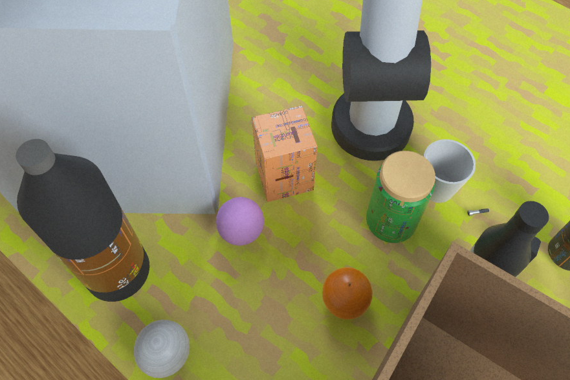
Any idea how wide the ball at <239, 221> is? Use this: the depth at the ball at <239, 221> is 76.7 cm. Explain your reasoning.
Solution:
Depth = 76.7 cm (as stated)
Edges: (216, 221), (263, 221)
Size in the image = 263 - 216 = 47 px
Focal length ~ 560 px
Actual size = depth * size in the image / focal length = 76.7 * 47 / 560 = 6.4 cm
